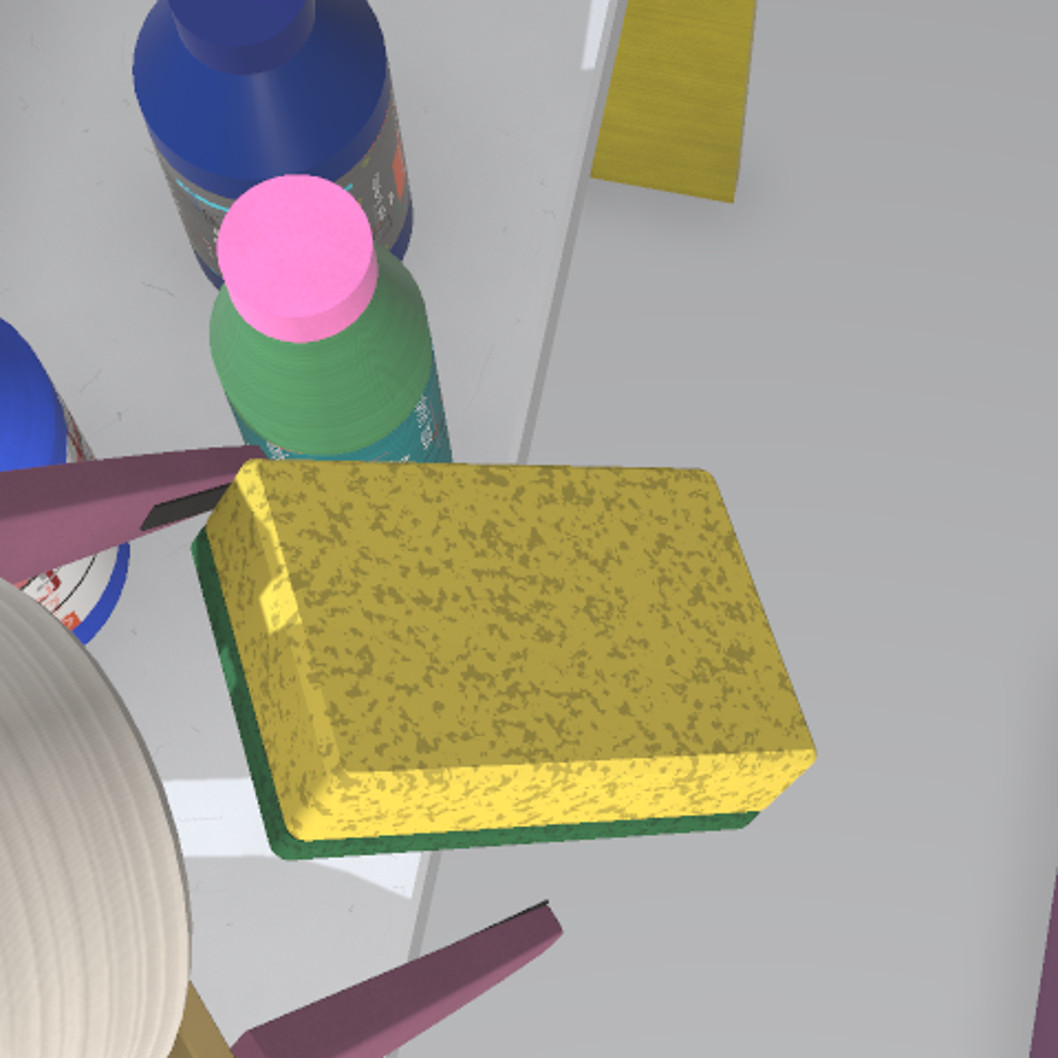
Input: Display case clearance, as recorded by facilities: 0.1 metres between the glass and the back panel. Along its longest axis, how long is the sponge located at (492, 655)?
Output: 0.098 metres
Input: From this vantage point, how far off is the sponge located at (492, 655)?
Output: 0.45 metres
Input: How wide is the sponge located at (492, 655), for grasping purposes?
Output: 0.066 metres
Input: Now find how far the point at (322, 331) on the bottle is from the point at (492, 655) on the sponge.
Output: 0.105 metres
